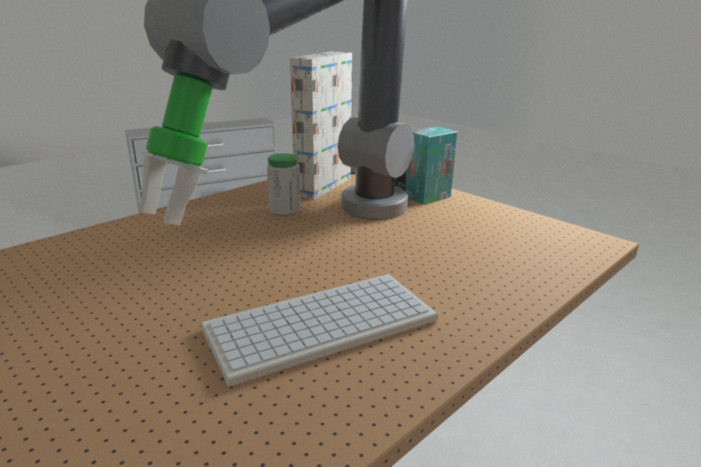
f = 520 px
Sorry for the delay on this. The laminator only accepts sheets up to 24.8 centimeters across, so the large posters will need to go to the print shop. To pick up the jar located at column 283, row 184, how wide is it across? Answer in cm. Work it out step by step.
Depth ≈ 105.8 cm
Edge pixels: (268, 185), (299, 183)
Span in the image = sqrt((299 - 268)^2 + (185 - 183)^2) = 31 px
Actual span = depth * span in the image / focal length = 105.8 * 31 / 520 = 6.3 cm
